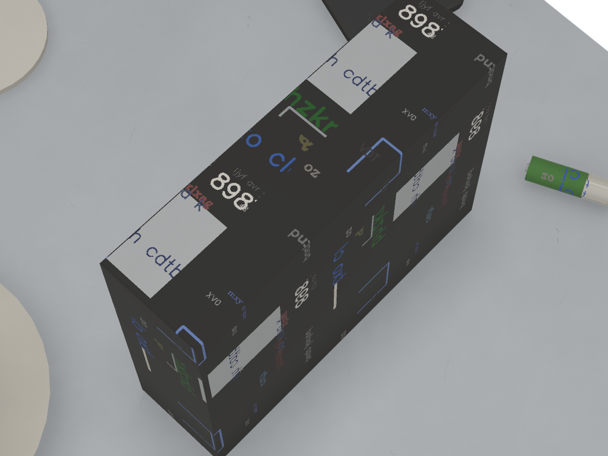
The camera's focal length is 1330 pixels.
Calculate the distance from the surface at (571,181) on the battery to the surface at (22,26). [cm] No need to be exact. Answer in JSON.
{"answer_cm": 33}
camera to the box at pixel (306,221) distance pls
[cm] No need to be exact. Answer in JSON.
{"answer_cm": 56}
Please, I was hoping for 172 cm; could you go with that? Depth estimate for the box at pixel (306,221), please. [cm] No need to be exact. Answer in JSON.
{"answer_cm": 56}
